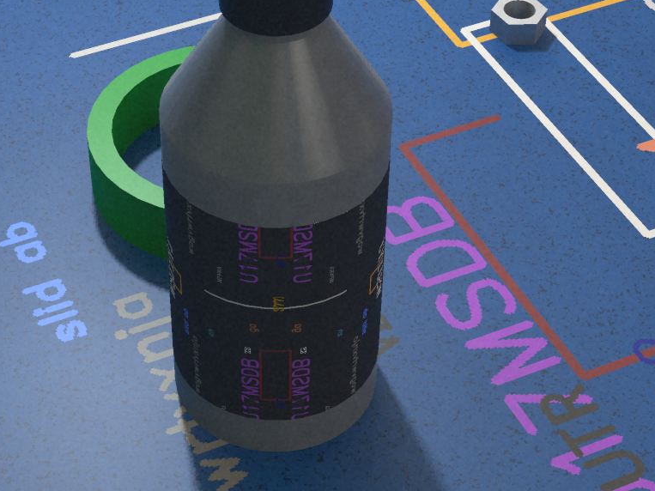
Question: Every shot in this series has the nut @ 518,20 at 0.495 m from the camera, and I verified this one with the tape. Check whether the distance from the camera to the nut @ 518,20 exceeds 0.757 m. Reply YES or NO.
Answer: NO

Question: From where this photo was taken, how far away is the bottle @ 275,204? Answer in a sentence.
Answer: It's 0.335 m away.

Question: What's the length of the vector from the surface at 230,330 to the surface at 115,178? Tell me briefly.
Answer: 0.08 m

